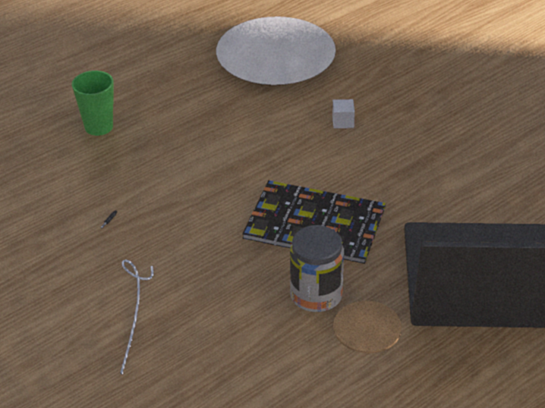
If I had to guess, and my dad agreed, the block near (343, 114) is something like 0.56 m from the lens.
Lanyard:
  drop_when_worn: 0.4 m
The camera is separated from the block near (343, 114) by 2.01 m.
